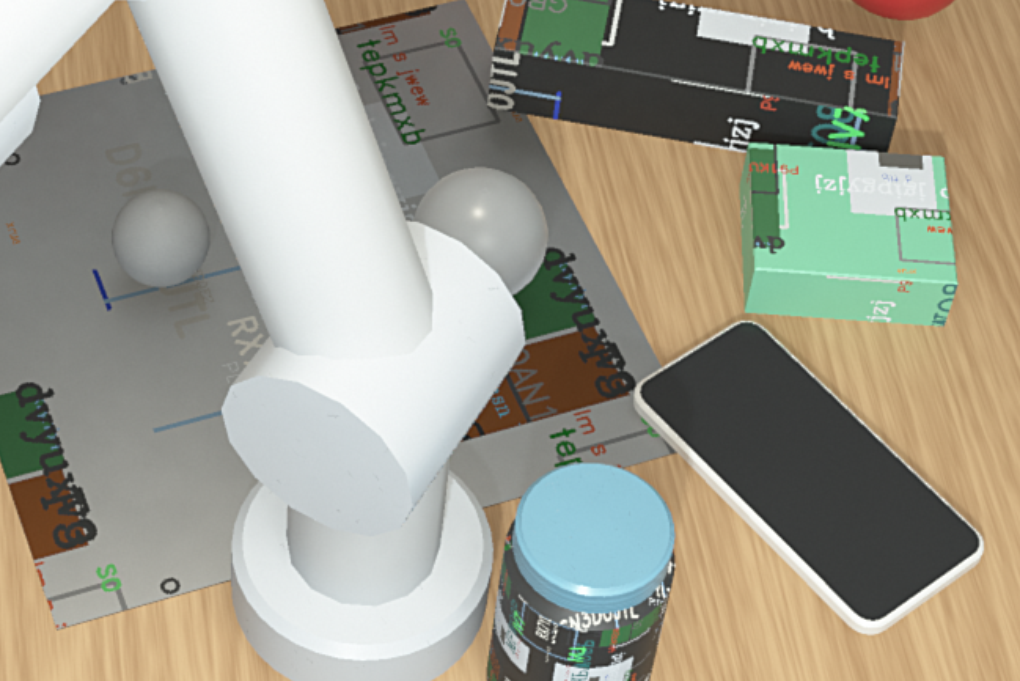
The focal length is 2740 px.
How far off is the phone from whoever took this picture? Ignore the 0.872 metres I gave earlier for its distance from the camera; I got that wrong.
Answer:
1.099 metres
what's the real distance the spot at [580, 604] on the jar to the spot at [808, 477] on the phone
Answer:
0.184 metres
